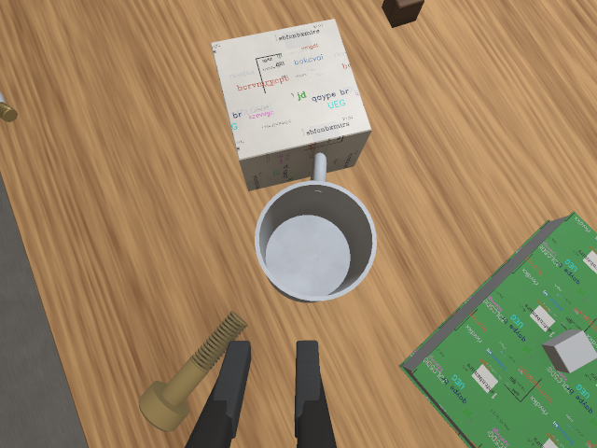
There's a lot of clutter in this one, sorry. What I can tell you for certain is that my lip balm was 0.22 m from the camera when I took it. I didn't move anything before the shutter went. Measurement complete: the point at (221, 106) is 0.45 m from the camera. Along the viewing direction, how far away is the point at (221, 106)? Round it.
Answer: 0.45 m from the camera.
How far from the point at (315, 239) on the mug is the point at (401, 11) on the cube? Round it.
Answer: It comes to 0.31 m.
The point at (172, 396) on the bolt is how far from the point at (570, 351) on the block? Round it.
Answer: 0.38 m
